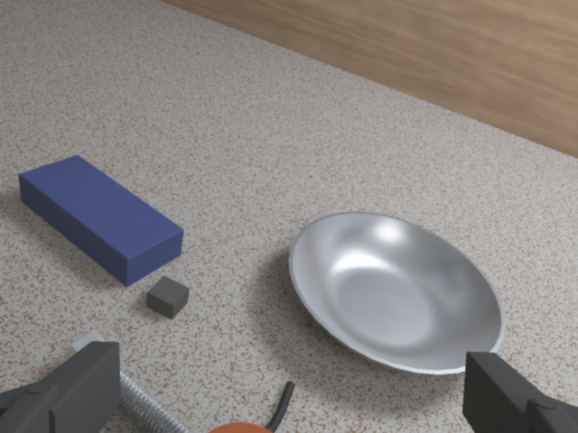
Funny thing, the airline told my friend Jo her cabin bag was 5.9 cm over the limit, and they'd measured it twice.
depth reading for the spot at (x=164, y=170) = 49.2 cm.
